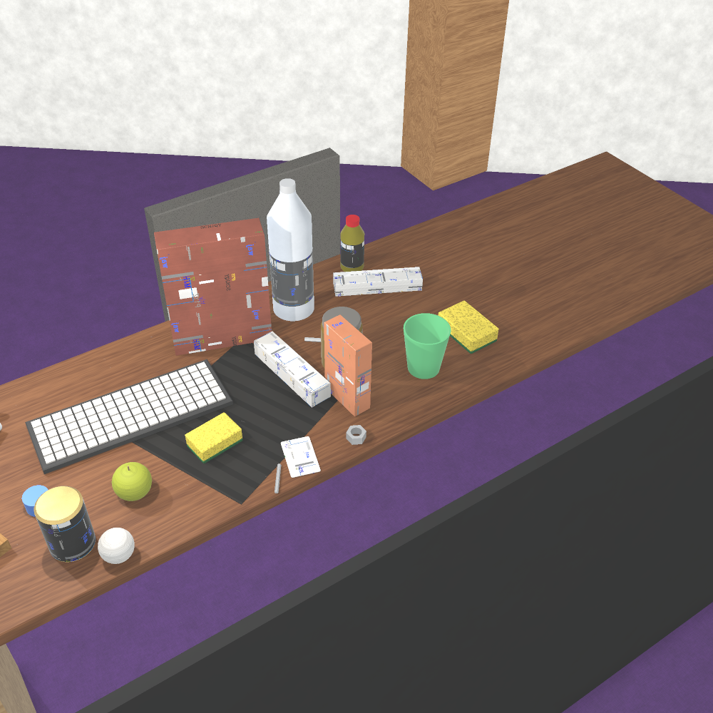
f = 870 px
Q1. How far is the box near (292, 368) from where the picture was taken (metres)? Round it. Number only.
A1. 1.7

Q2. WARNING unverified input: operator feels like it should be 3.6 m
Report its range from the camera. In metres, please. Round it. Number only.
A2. 1.7

